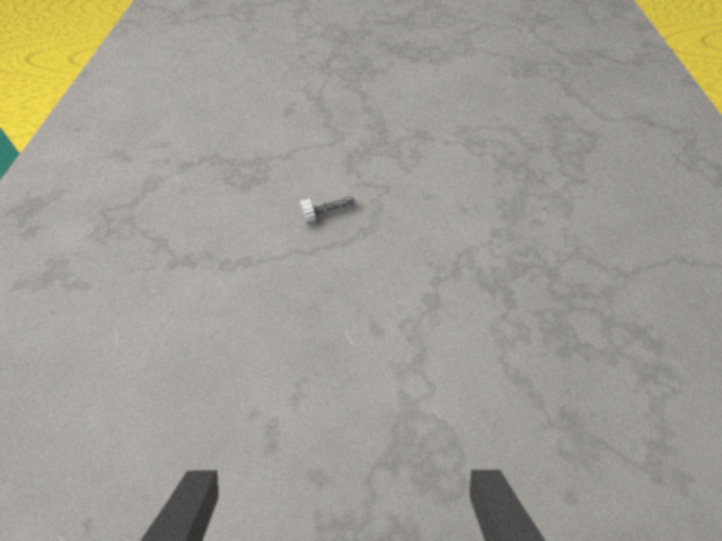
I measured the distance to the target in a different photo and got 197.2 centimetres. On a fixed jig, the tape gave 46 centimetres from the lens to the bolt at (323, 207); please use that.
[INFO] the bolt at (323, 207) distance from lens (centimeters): 46
